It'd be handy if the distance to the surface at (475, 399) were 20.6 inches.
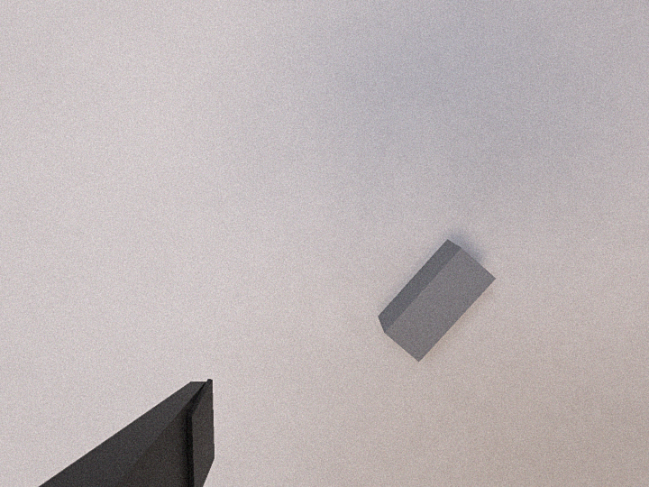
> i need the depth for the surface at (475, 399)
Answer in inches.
12.1 inches
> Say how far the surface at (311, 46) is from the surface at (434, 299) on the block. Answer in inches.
5.3 inches
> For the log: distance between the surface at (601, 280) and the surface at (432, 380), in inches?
4 inches
